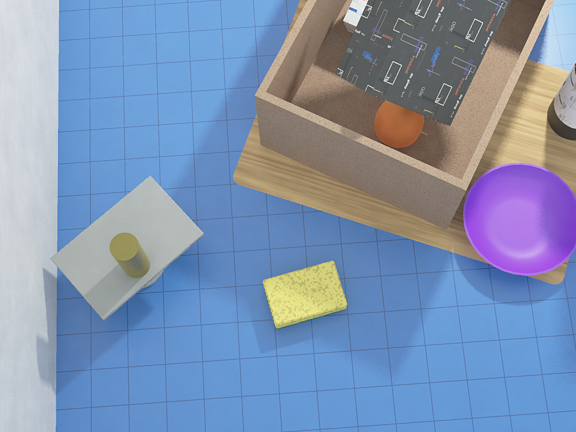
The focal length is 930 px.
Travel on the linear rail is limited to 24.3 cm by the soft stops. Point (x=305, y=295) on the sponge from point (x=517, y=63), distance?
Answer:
42 cm
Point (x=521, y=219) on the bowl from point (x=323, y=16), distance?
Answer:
40.9 cm
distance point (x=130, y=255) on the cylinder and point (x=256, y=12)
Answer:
49.5 cm
